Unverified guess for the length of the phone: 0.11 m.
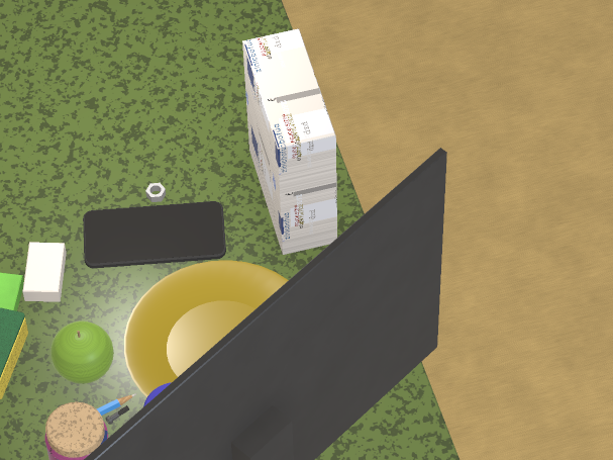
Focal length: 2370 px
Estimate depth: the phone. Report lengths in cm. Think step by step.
Physical size ≈ 15.7 cm
Endpoints: (83, 240), (223, 229)
Apparent size = √((223 - 83)² + (240 - 229)²) = 140 px
Distance from the camera = focal length × physical size / apparent size = 2370 × 15.7 / 140 = 265.8 cm
